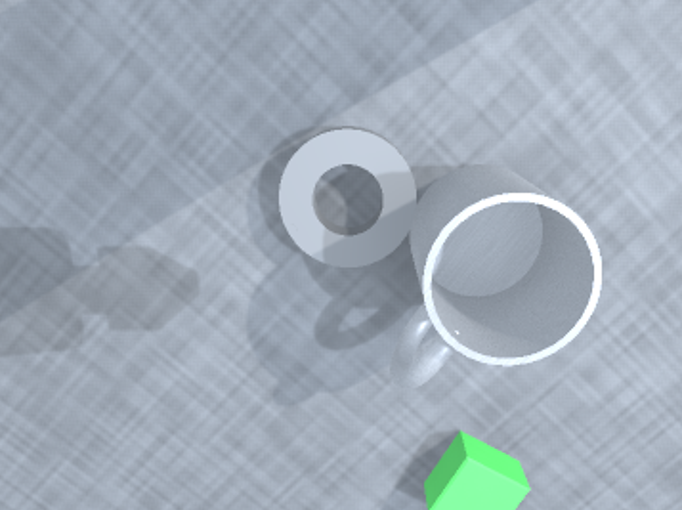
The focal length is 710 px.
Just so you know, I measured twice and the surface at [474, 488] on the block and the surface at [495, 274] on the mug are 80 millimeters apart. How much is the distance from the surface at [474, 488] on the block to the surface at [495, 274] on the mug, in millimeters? 80
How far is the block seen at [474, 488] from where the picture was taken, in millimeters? 253
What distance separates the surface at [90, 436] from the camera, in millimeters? 278
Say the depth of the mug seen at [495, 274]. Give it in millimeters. 254
